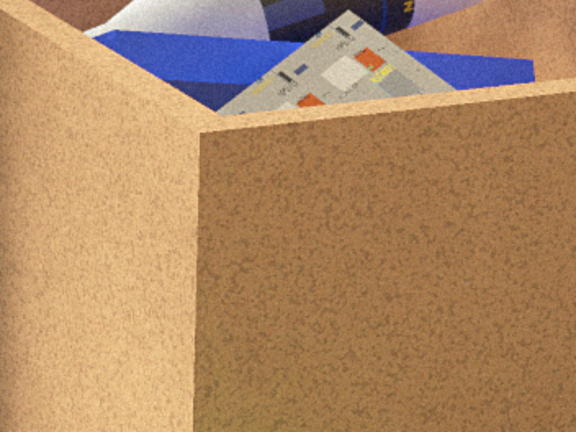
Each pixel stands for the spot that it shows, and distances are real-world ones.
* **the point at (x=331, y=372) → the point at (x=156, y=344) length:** 57 mm
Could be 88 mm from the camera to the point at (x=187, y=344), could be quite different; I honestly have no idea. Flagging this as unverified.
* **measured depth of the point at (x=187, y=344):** 900 mm
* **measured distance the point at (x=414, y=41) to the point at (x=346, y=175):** 653 mm
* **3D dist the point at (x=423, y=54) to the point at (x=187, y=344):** 405 mm
